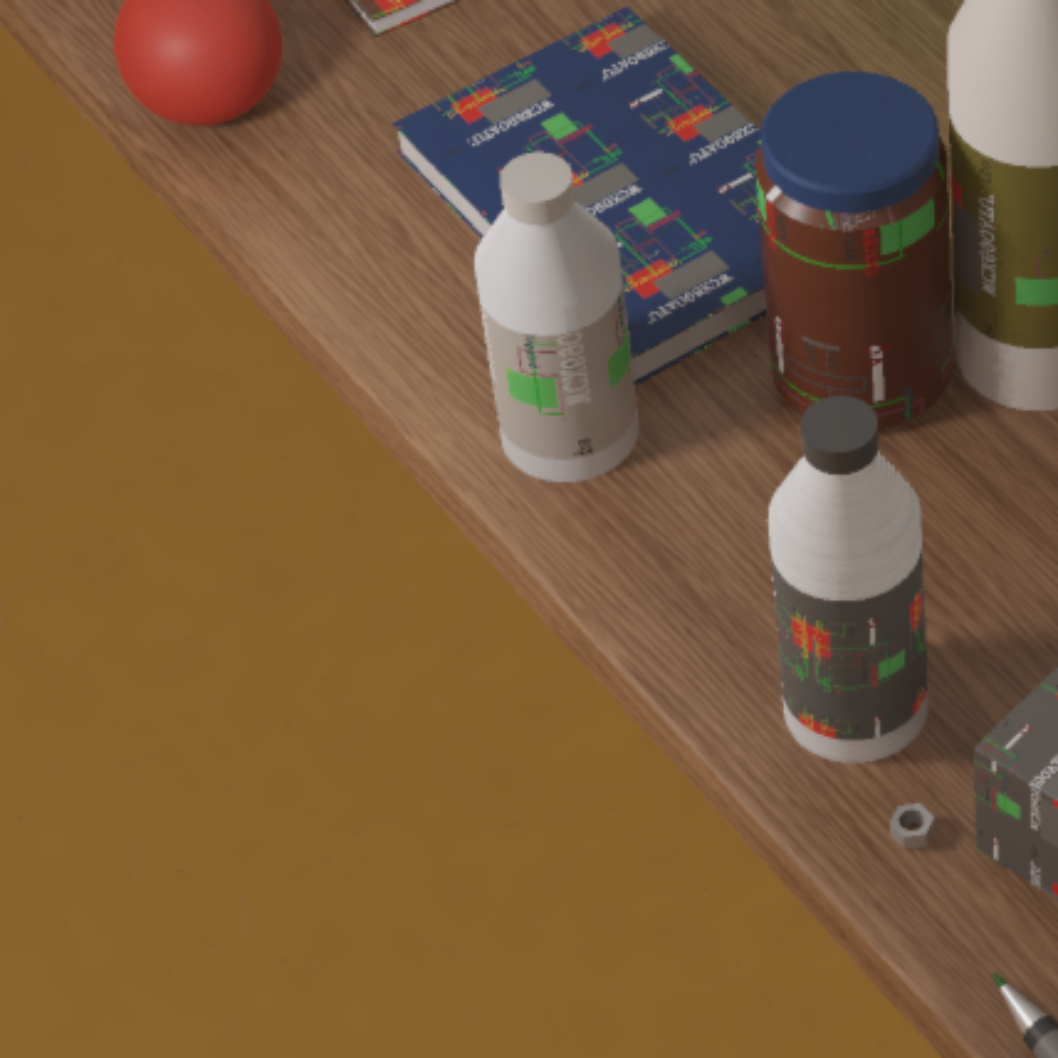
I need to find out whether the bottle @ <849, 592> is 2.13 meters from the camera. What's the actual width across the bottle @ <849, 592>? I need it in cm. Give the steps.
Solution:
Distance ~ 163.4 cm
Edges: (774, 582), (922, 576)
Size in the image = sqrt((922 - 774)**2 + (582 - 576)**2) = 148 px
Focal length ~ 4100 px
Actual size = distance * size in the image / focal length = 163.4 * 148 / 4100 = 5.9 cm
